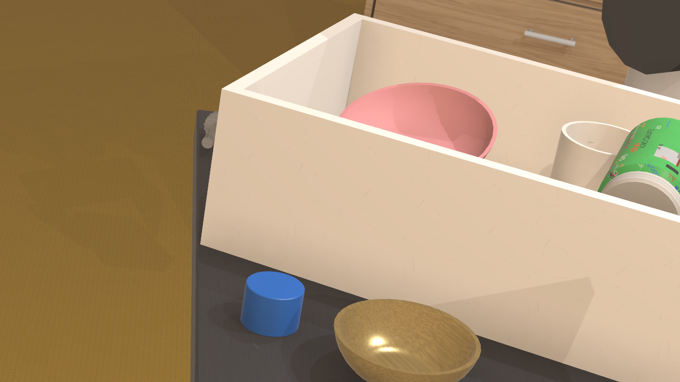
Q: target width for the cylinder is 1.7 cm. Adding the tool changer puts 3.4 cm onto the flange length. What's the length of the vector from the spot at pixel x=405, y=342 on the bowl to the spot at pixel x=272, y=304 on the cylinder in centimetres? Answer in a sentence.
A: My estimate is 9cm.
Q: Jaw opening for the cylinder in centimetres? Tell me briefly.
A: 3.8cm wide.
